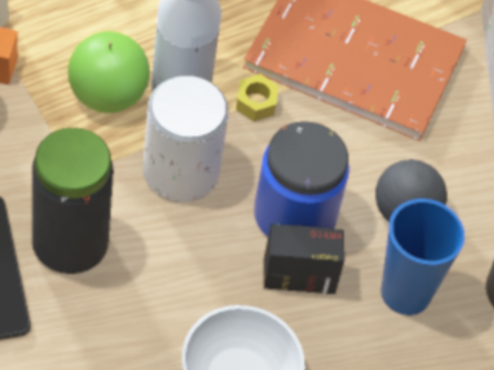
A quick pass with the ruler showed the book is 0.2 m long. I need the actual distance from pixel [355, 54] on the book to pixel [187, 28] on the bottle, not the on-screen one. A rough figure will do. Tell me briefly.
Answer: Straight line: 0.2 m.
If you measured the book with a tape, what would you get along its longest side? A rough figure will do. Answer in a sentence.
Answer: You said it's 0.2 m.
